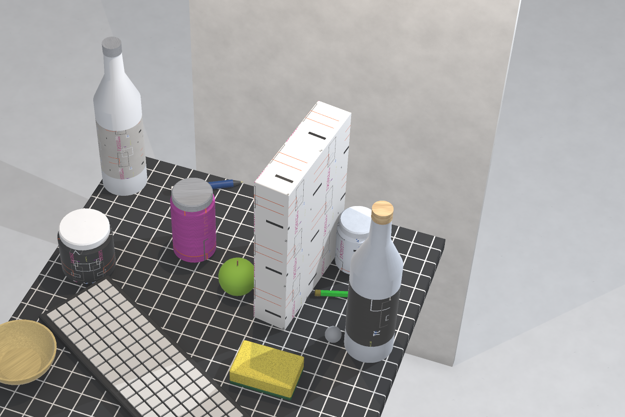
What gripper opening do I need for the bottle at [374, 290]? 0.07 metres.
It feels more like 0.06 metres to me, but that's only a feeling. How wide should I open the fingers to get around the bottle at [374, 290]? 0.07 metres.
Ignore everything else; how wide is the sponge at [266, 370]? 0.07 metres.
